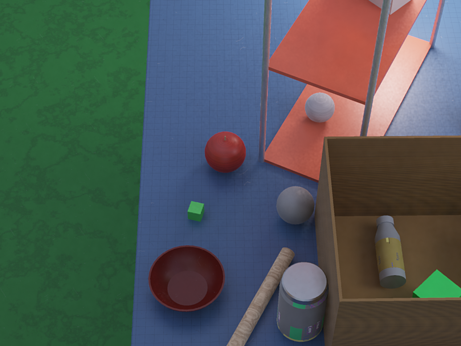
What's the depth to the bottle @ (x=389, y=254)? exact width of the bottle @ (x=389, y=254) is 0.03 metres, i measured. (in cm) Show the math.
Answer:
True size ≈ 3.0 cm (given)
Edges: (376, 253), (401, 250)
Apparent size = √((401 − 376)² + (253 − 250)²) = 25 px
Focal length ≈ 930 px
Depth = focal length × true size ÷ apparent size = 930 × 3.0 ÷ 25 = 111.6 cm
